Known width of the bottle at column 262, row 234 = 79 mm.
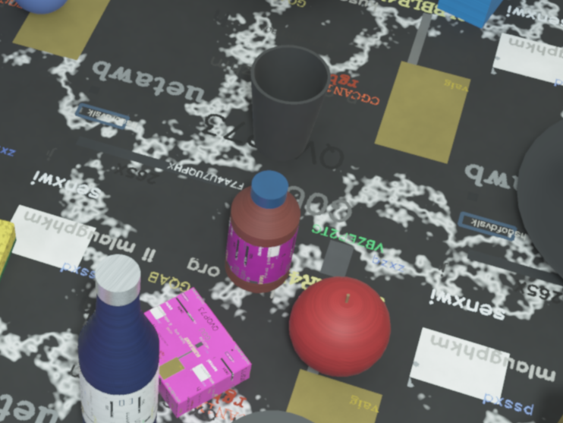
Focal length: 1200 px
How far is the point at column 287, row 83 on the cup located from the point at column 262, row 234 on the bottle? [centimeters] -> approx. 29 centimetres
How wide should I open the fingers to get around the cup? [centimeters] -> approx. 8.8 centimetres
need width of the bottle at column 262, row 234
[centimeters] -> 7.9 centimetres
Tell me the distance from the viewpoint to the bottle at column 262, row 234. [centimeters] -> approx. 138.6 centimetres
